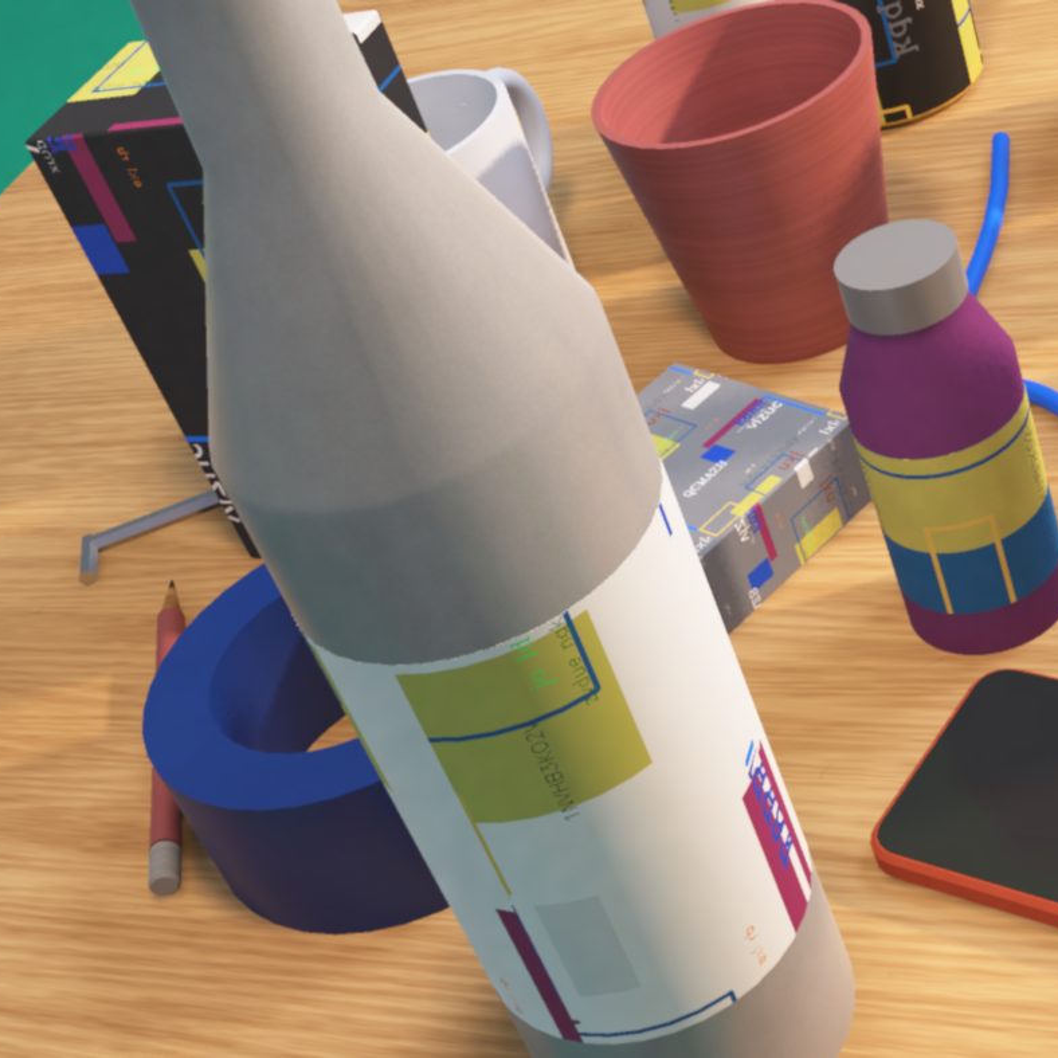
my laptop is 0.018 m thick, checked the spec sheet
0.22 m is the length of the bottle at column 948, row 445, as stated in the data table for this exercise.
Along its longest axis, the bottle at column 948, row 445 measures 0.22 m.
